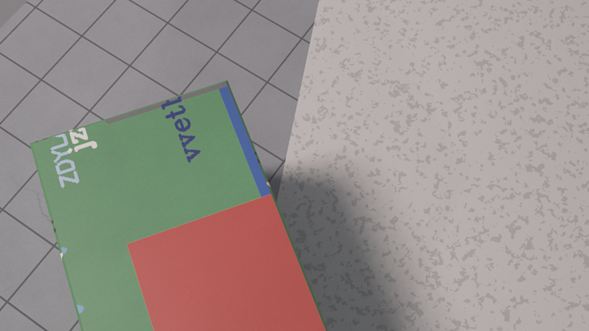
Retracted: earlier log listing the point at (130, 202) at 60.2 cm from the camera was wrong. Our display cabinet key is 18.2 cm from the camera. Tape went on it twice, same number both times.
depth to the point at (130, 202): 24.2 cm
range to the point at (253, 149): 25 cm
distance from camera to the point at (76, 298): 23 cm
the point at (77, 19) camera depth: 36 cm
